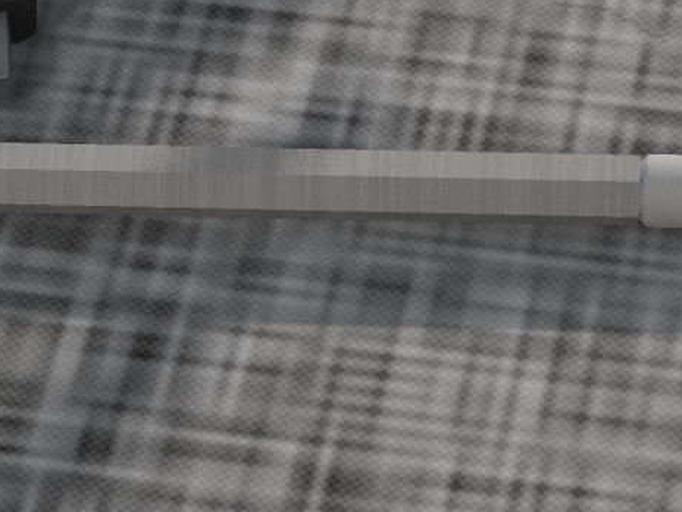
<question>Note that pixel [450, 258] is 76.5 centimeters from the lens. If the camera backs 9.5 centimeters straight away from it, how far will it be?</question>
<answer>86 centimeters.</answer>
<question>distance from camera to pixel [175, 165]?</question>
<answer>Roughly 76.6 centimeters.</answer>
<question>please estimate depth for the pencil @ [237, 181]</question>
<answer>Roughly 76.5 centimeters.</answer>
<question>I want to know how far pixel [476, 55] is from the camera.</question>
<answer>Roughly 79.6 centimeters.</answer>
